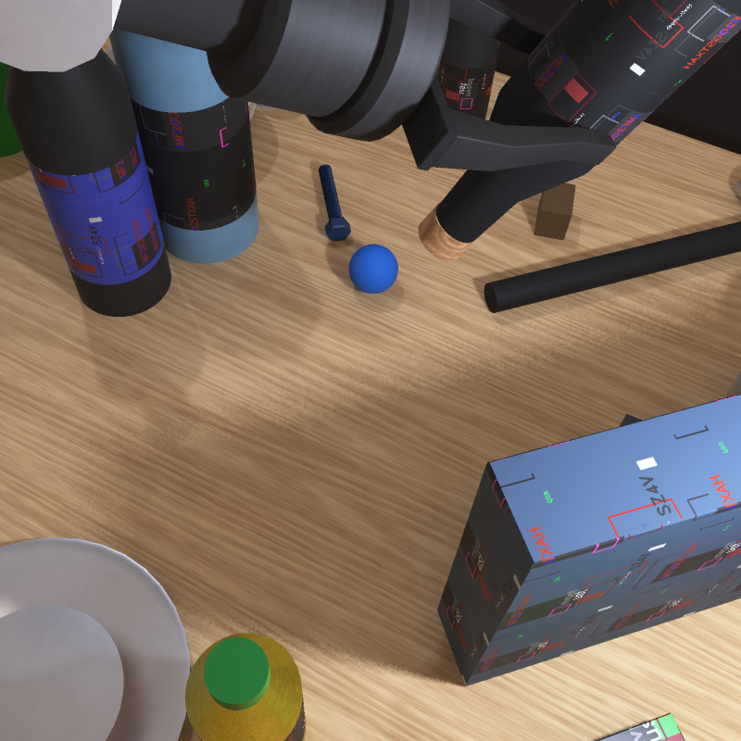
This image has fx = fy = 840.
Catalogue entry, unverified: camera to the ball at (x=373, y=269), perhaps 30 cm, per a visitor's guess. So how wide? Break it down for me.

Distance from the camera ≈ 65.9 cm
Edge pixels: (349, 268), (397, 268)
Size in the image = 397 - 349 = 48 px
Physical size = distance from the camera · size in the image / focal length = 65.9 · 48 / 840 = 3.8 cm
